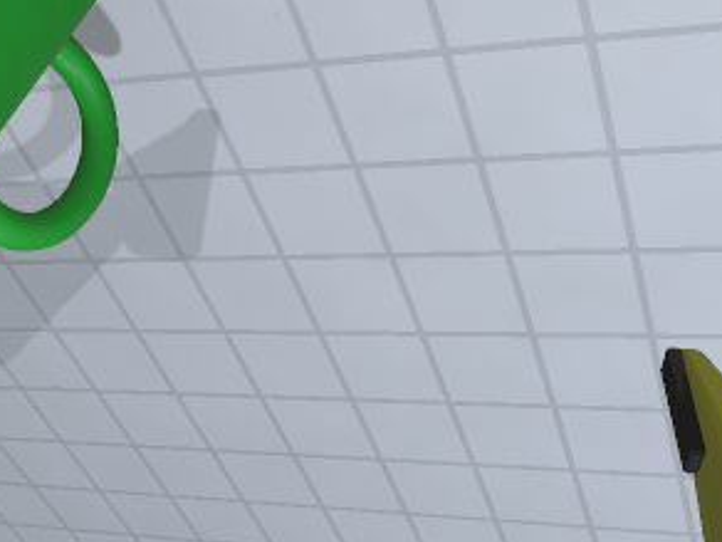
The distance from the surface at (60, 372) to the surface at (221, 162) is 166 mm.
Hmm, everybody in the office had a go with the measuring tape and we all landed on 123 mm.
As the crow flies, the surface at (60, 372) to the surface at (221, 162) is 123 mm.
